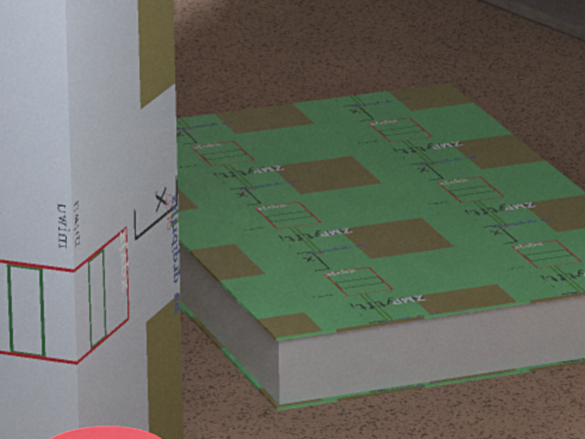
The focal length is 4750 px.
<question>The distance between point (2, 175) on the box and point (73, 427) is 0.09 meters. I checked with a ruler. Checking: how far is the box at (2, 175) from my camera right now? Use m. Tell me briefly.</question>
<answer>The depth is 1.58 meters.</answer>
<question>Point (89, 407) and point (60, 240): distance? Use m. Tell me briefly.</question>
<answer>It comes to 0.06 meters.</answer>
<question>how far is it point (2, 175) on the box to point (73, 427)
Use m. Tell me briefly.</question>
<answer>It comes to 0.09 meters.</answer>
